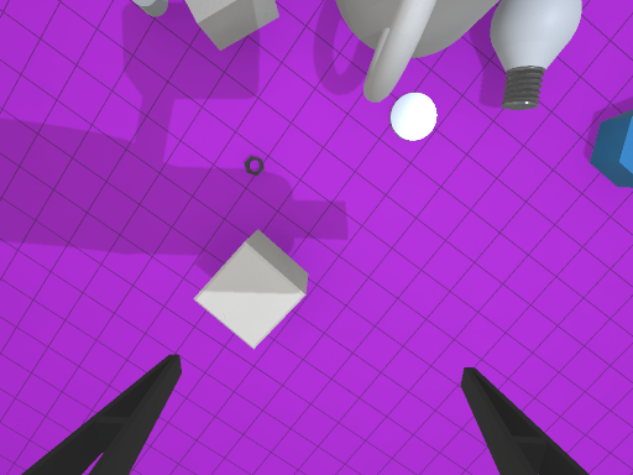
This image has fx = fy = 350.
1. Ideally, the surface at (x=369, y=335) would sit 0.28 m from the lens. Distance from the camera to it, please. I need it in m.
0.221
